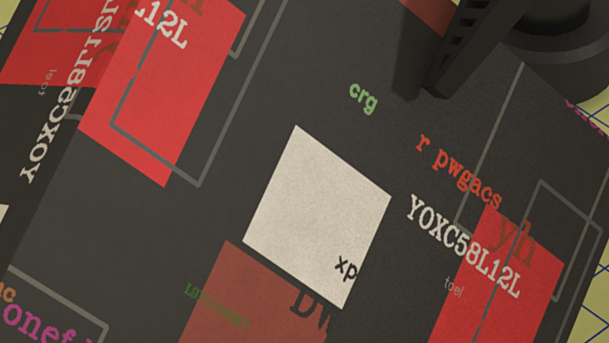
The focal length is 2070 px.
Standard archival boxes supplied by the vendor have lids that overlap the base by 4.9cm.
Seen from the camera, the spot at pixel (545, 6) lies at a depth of 96.3cm.
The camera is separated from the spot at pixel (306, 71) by 57.7cm.
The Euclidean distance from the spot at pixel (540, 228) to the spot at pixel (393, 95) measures 7.5cm.
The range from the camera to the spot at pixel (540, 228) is 64cm.
